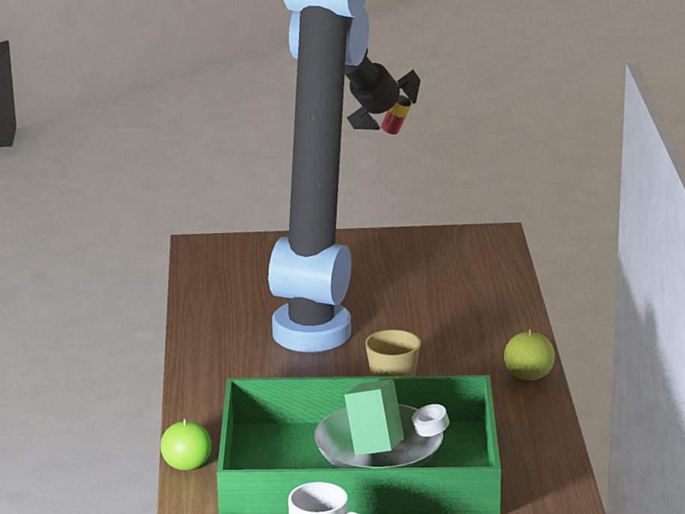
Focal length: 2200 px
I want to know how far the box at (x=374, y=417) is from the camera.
9.9 feet.
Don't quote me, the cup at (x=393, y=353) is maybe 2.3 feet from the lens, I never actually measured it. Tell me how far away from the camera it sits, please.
10.8 feet.
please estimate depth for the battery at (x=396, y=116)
12.1 feet.
